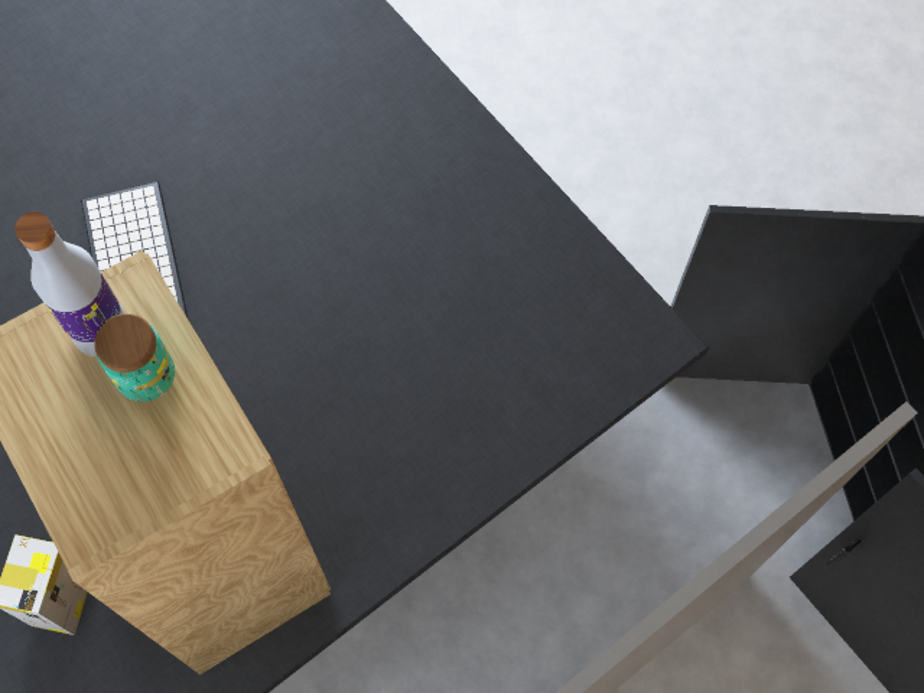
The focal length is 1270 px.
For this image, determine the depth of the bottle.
116.7 centimeters

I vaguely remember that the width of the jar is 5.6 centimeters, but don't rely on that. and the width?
6.1 centimeters

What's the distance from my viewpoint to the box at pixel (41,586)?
170.1 centimeters

